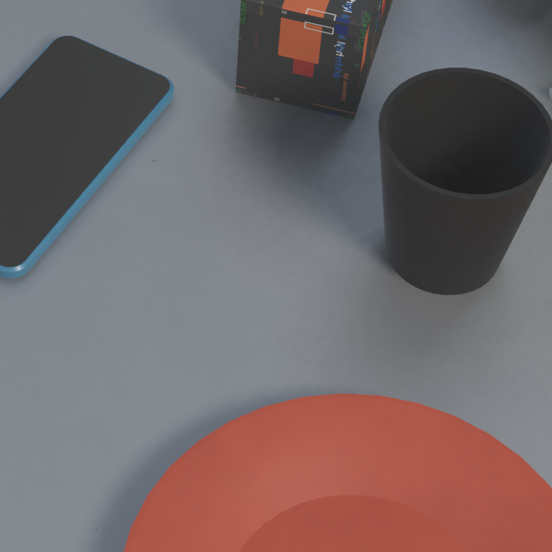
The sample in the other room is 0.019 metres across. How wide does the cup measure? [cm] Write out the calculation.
Depth ≈ 83.7 cm
Edges: (379, 142), (525, 214)
Span in pixels = √((525 - 379)² + (214 - 142)²) = 163 px
Focal length ≈ 1780 px
Actual span = depth · span in pixels / focal length = 83.7 · 163 / 1780 = 7.7 cm
